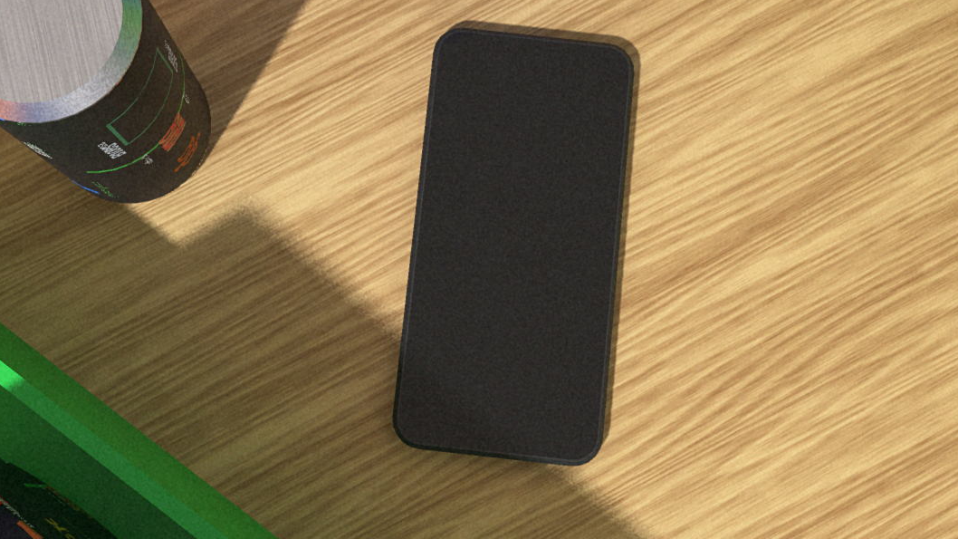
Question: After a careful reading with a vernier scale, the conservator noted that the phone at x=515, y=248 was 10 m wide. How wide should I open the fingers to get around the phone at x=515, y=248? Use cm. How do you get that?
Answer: 10 m can't be right, so I'll go by the picture.
Depth ≈ 47.4 cm
Opposite edges: (413, 235), (617, 257)
Apparent span = √((617 − 413)² + (257 − 235)²) = 205 px
Focal length ≈ 1440 px
True span = depth × apparent span ÷ focal length = 47.4 × 205 ÷ 1440 = 6.7 cm
